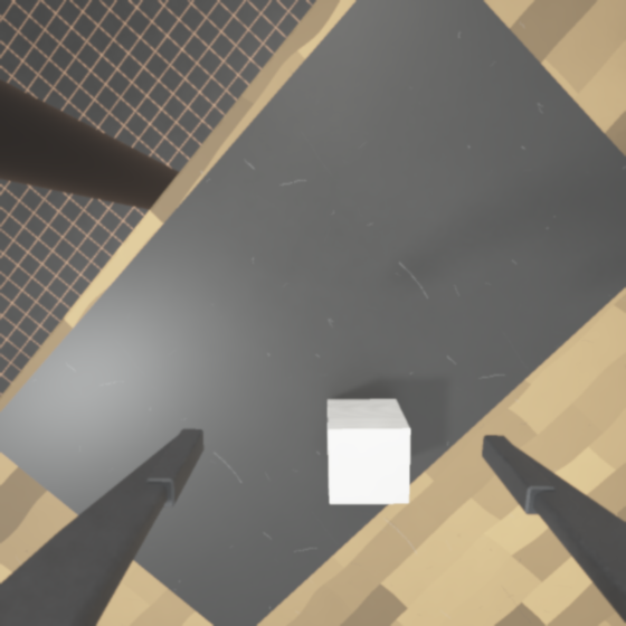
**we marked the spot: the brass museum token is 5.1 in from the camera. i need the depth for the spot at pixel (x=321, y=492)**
10.2 in

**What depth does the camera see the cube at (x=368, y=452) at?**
8.3 in

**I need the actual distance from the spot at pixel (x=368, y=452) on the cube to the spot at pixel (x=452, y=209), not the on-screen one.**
5.5 in

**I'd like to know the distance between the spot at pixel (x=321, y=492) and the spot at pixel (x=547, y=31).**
11.3 in

